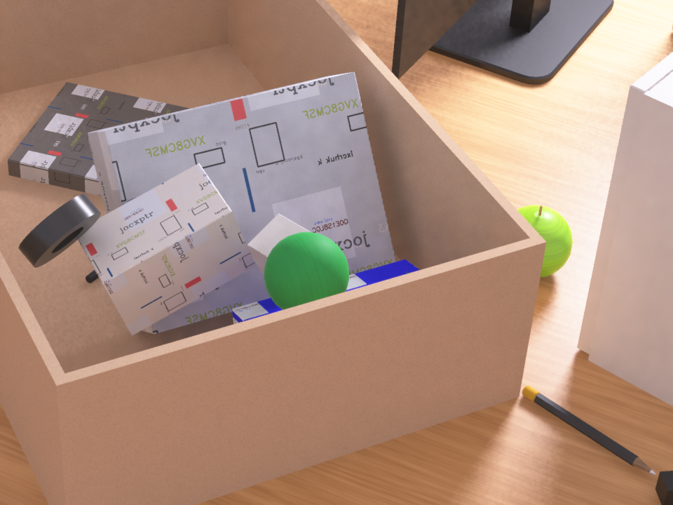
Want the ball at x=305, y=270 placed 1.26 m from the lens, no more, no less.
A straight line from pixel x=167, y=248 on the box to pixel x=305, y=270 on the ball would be 0.12 m long.
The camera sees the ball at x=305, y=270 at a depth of 1.25 m.
